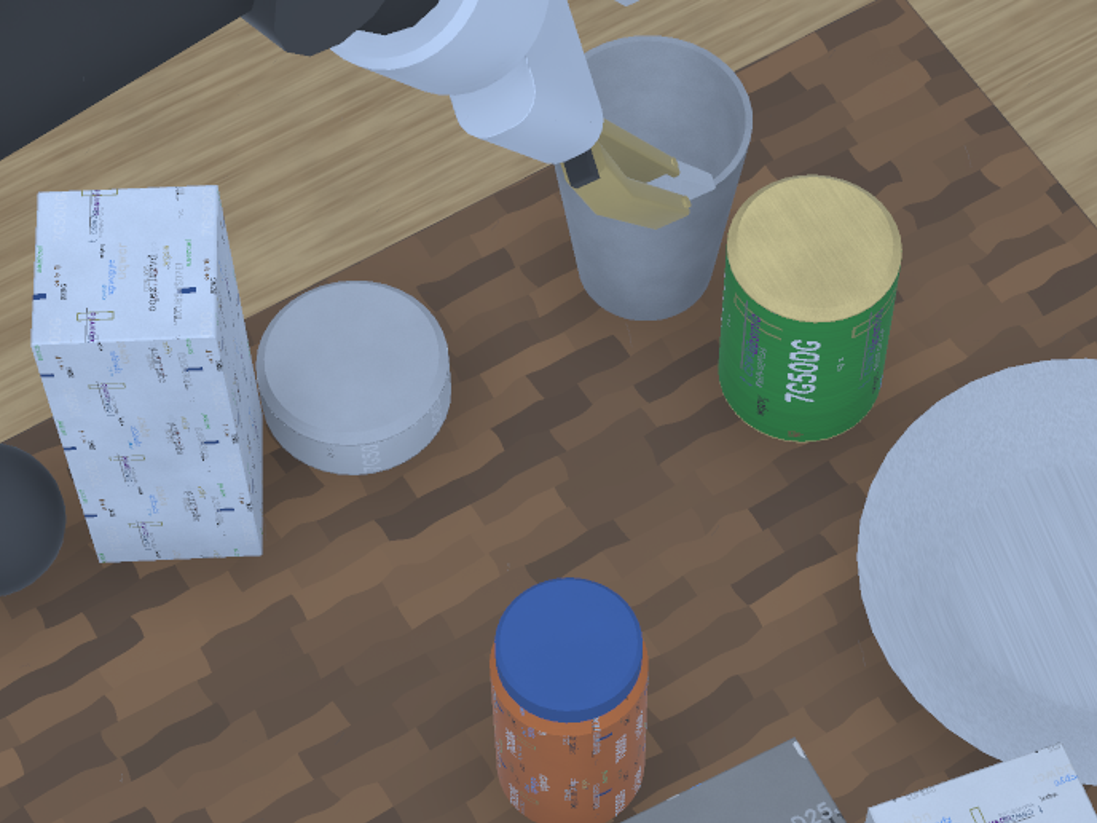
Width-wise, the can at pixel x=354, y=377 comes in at 8.4 centimeters.
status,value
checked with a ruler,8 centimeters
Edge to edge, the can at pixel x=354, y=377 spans 8 centimeters.
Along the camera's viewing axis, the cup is 127.8 centimeters out.
